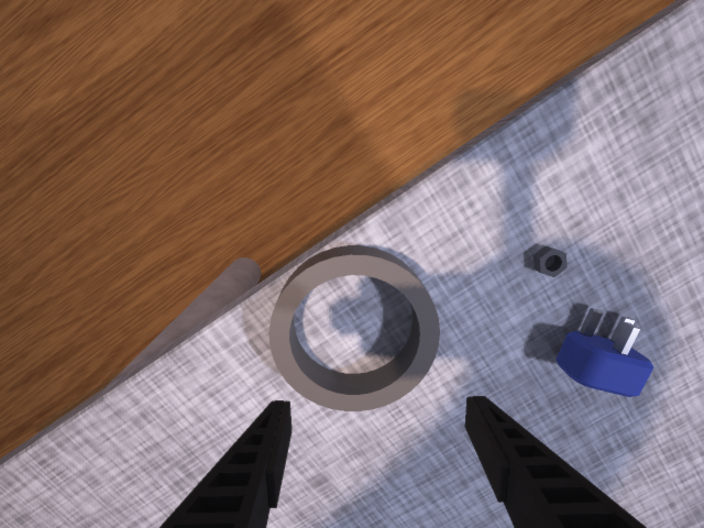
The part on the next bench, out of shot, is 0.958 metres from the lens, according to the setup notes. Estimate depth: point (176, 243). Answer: About 1.084 metres.
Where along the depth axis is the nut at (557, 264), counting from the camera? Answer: About 0.239 metres.
